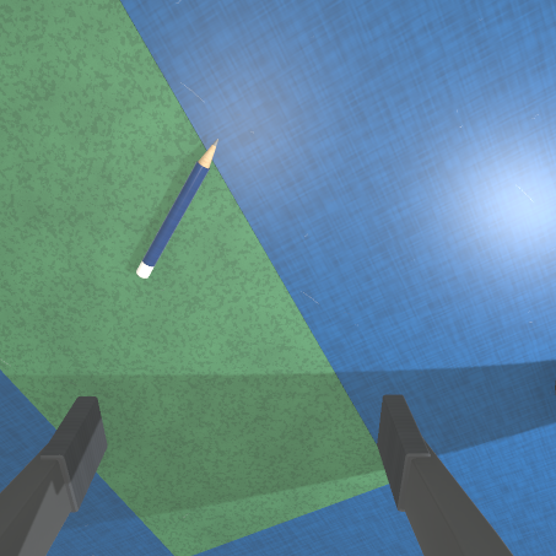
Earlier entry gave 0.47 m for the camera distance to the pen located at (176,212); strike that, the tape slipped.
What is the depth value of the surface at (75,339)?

Roughly 0.345 m.

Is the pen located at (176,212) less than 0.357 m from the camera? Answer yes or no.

Yes.

